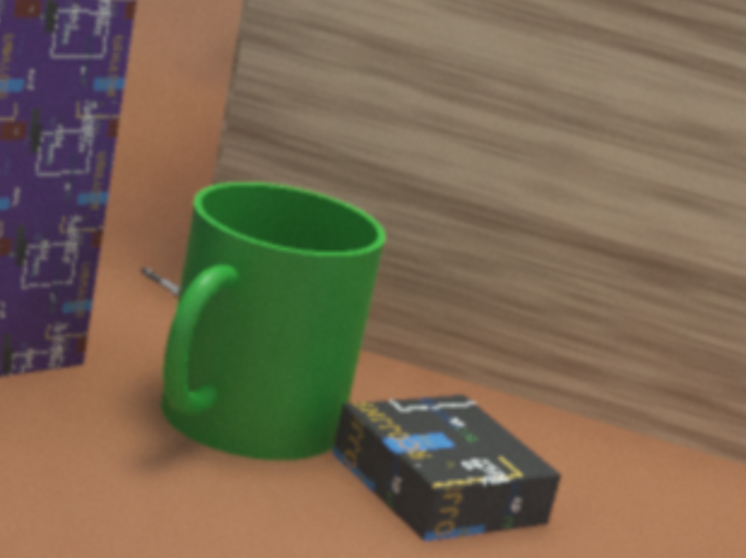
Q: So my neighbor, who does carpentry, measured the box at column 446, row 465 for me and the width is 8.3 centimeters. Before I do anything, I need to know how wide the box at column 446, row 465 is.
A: 8.3 centimeters
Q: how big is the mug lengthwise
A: 12.9 centimeters
